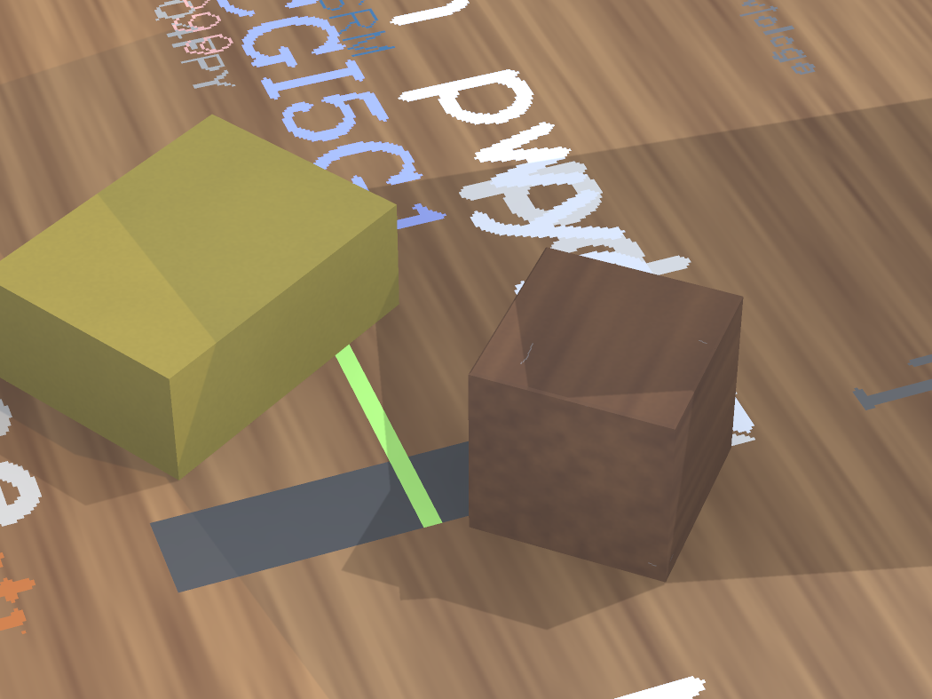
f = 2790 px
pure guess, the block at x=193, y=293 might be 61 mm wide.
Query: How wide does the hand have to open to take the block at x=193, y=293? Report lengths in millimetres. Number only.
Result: 57
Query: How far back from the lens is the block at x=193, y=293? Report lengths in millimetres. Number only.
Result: 419
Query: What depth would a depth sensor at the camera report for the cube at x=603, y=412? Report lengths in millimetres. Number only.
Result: 386
